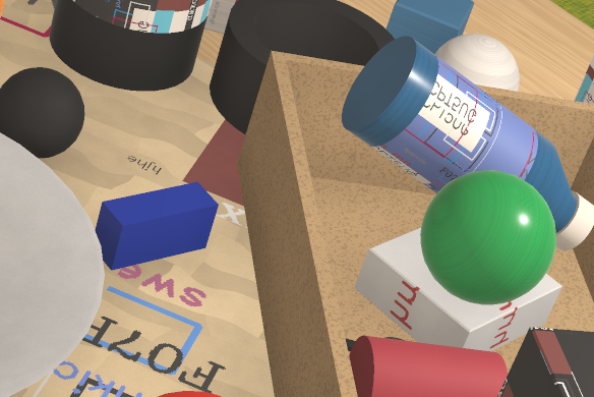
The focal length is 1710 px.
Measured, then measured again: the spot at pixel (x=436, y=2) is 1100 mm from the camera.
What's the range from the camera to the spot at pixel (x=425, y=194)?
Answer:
990 mm
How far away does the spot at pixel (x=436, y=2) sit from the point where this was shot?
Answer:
1100 mm
